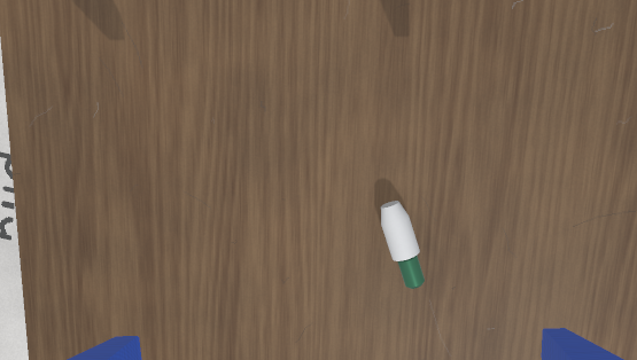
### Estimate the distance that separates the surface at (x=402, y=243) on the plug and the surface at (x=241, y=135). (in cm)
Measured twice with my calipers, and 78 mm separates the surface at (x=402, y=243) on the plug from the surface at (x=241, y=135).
7.8 cm

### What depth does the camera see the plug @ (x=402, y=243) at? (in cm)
18.5 cm

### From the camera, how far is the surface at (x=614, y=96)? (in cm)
17.5 cm

